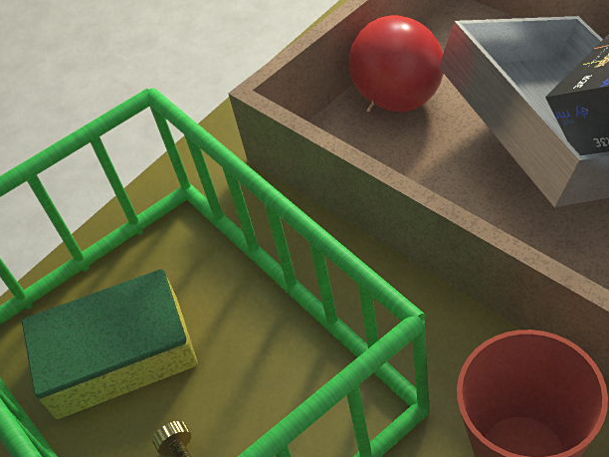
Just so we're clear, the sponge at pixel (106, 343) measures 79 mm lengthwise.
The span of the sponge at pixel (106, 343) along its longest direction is 79 mm.
